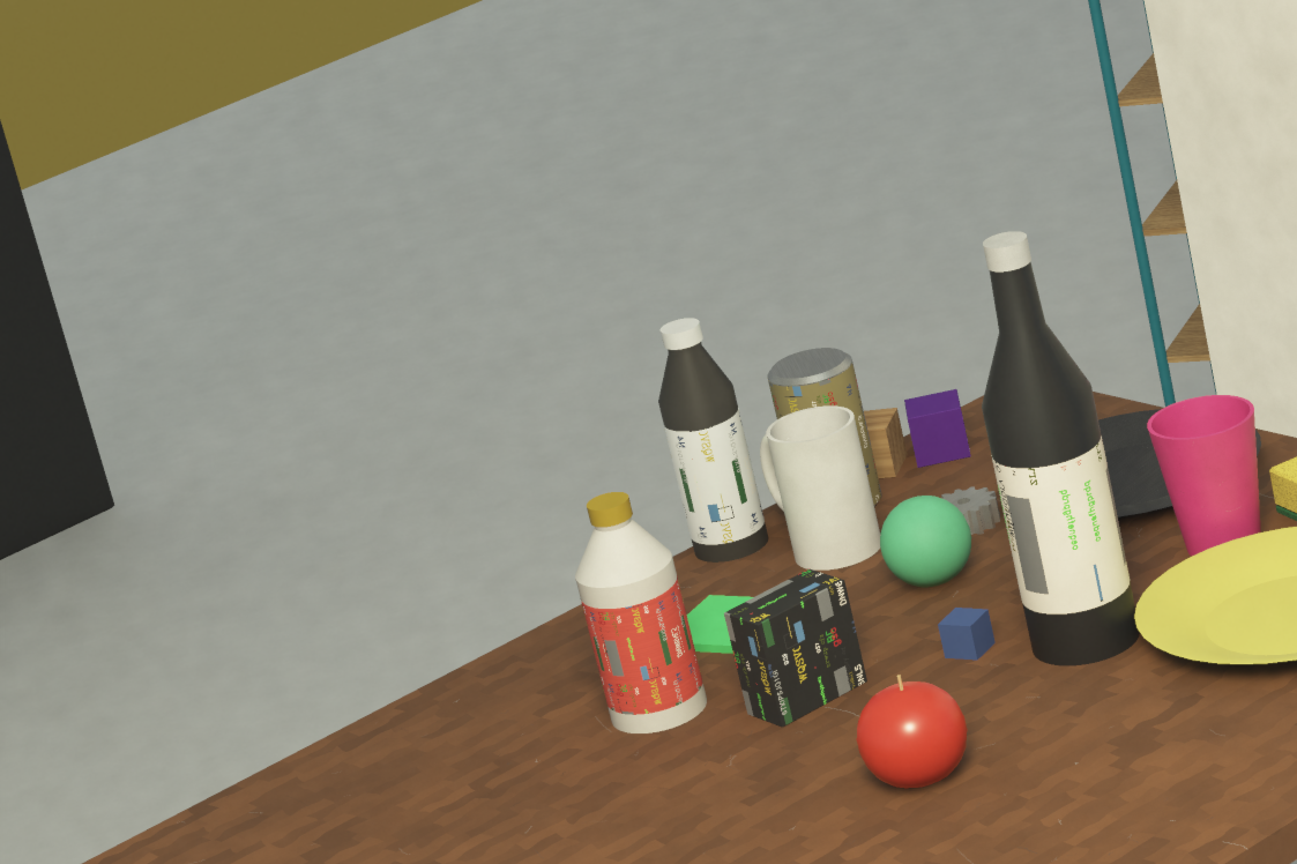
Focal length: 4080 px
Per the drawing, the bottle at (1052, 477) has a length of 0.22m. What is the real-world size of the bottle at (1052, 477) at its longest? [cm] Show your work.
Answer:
Real size ≈ 22.0 cm (given)
No estimate is needed, so the answer is 22.0 cm.
